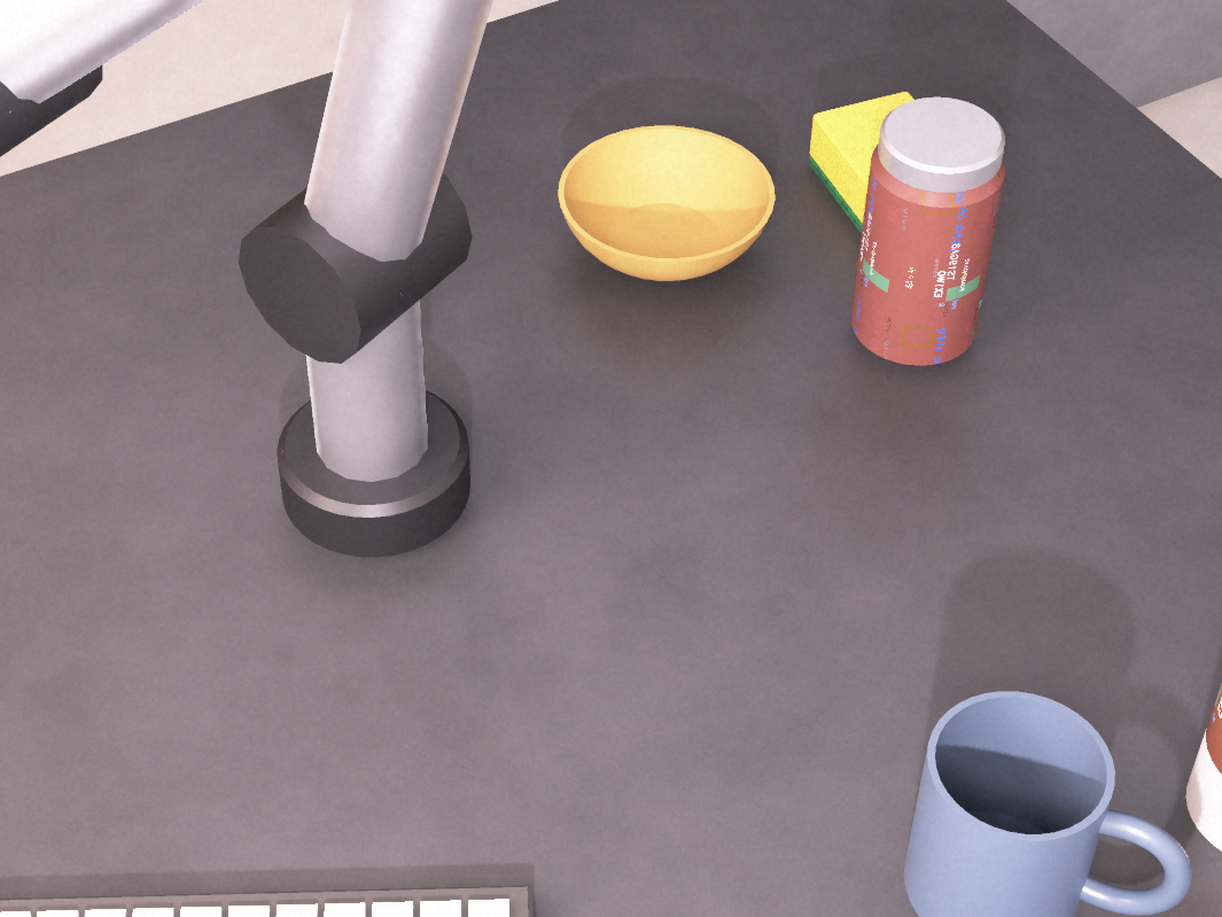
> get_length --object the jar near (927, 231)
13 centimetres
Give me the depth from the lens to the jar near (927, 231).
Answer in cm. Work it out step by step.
Physical size = 13.0 cm (your figure)
Edge pixels: (905, 364), (949, 97)
Size in the image = sqrt((949 - 905)^2 + (364 - 97)^2) = 271 px
Focal length: about 2210 px
Distance from the camera = focal length * physical size / size in the image = 2210 * 13.0 / 271 = 106.0 cm
